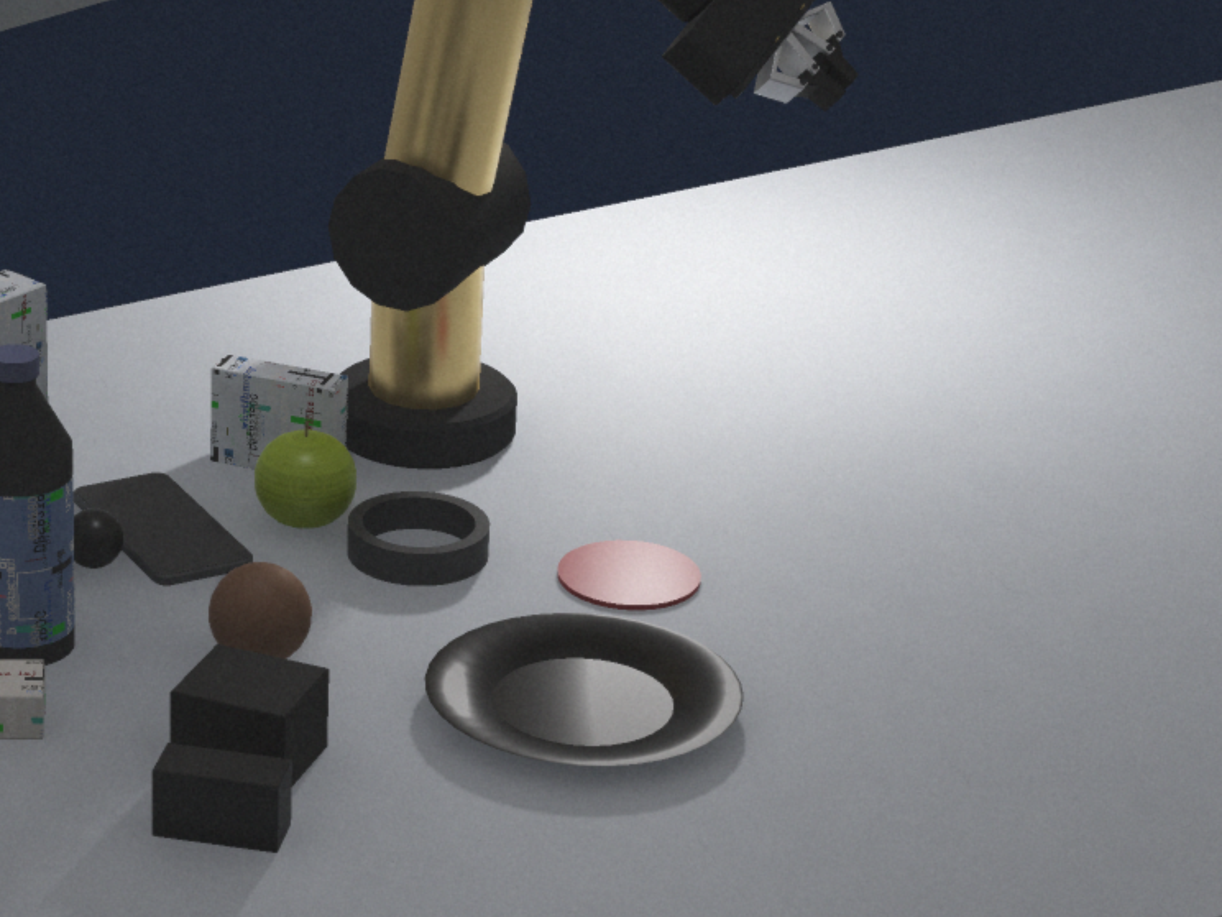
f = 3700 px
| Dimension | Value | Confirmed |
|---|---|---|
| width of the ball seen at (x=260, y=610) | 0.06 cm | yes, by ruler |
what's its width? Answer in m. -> I think there's been a mix-up: it looks like 0.06m, not 0.06 cm.
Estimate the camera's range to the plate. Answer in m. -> 2.32m
